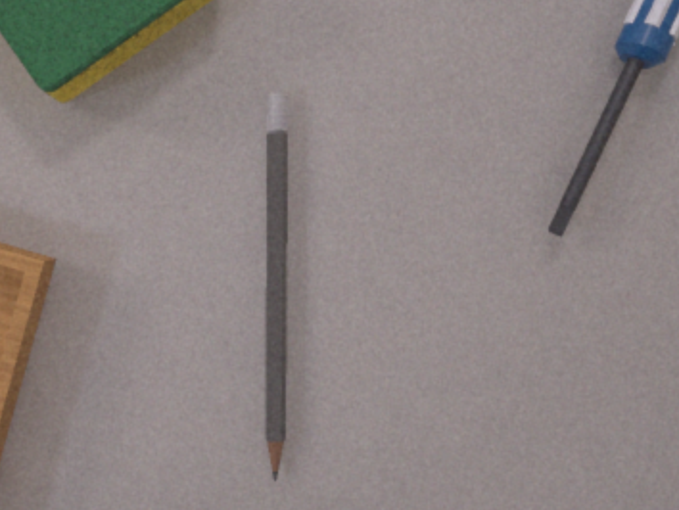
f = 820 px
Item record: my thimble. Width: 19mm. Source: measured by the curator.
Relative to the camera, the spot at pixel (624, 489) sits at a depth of 323mm.
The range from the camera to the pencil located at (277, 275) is 296mm.
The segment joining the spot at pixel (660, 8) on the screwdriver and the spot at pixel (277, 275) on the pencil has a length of 158mm.
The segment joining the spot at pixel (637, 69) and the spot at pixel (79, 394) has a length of 230mm.
